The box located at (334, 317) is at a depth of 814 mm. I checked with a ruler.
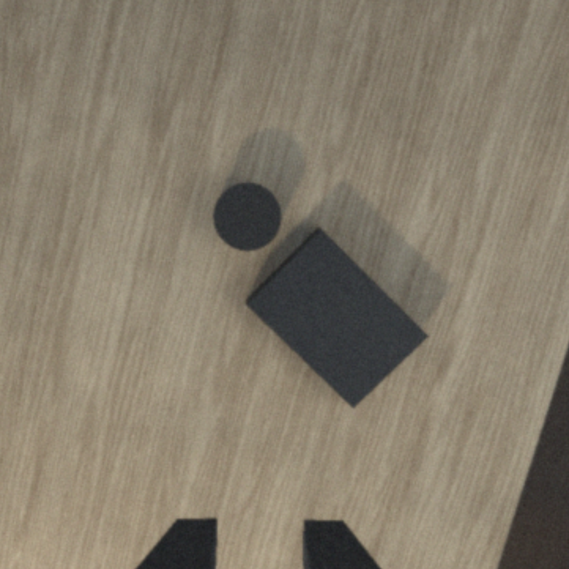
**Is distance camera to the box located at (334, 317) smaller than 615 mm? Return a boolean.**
false

